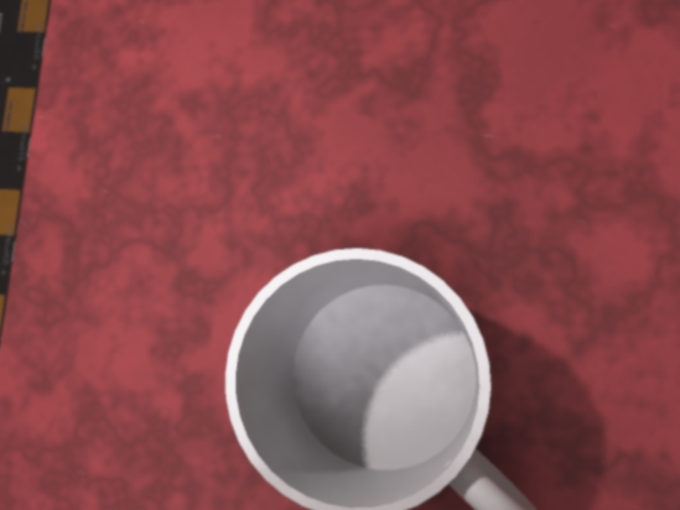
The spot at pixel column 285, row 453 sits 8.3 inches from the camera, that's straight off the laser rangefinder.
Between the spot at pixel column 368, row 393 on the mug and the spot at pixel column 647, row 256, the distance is 4.2 inches.
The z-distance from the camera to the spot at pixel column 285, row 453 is 8.3 inches.
